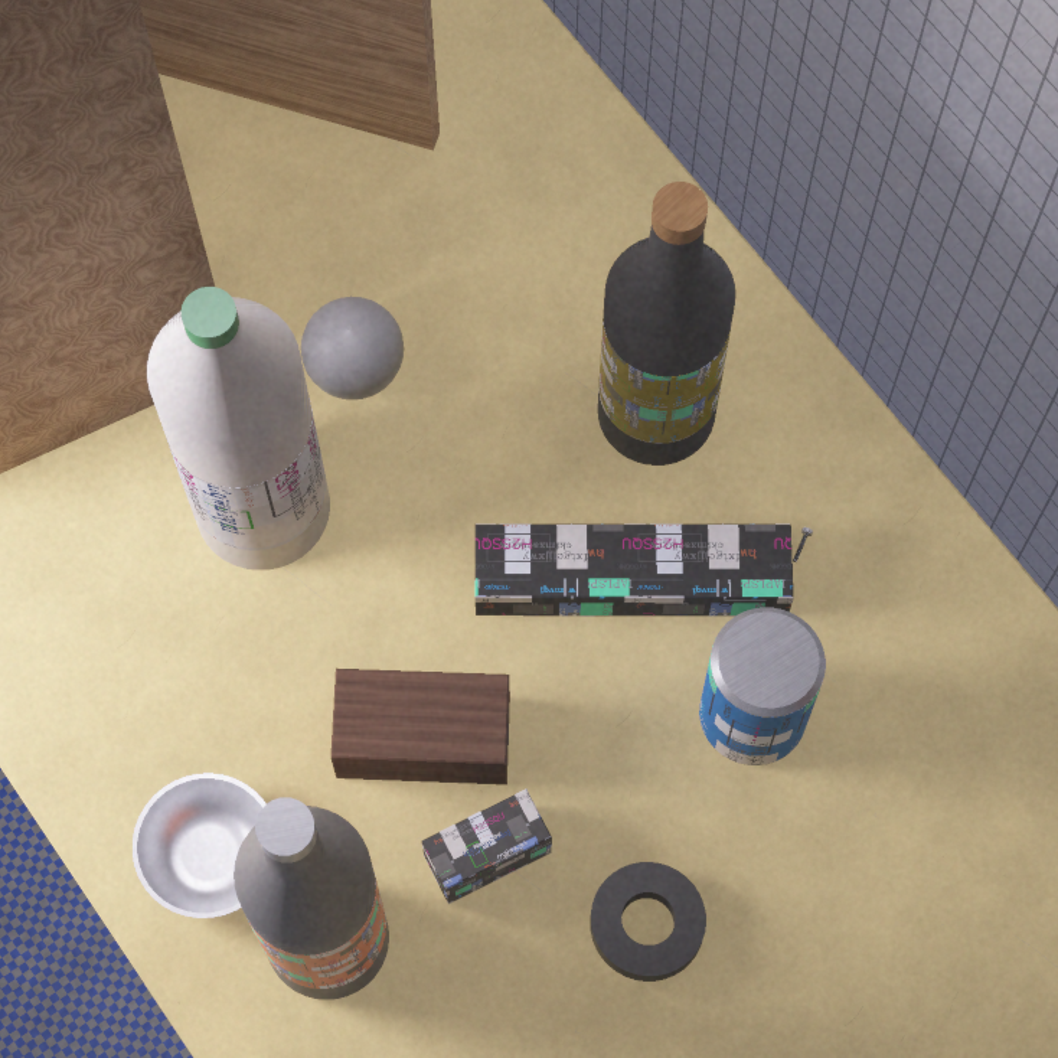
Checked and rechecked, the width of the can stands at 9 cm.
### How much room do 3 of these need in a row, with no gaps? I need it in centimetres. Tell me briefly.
Going by the figure you gave, it's 27 cm.

